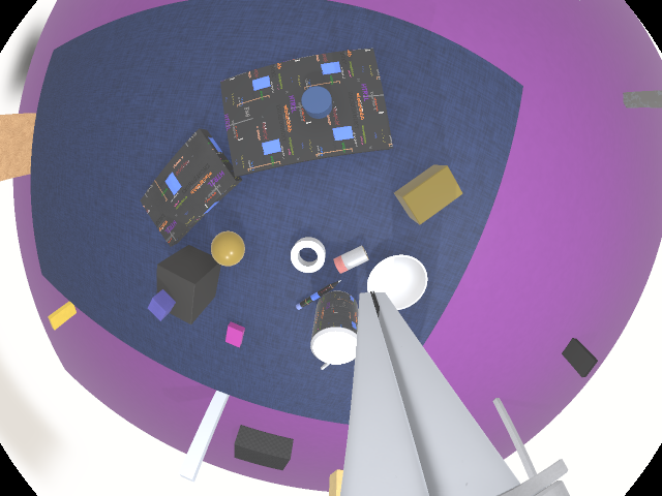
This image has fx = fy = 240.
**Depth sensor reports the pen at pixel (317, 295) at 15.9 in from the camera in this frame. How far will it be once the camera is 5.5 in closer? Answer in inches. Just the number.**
10.4

